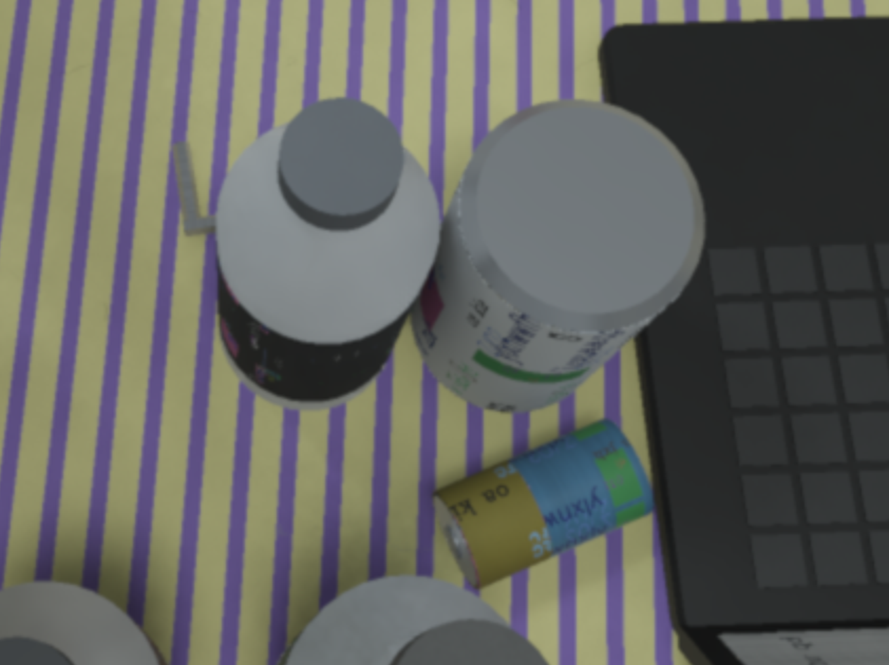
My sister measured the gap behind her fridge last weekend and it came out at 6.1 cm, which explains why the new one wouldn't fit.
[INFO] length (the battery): 6.4 cm.
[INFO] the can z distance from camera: 39.8 cm.
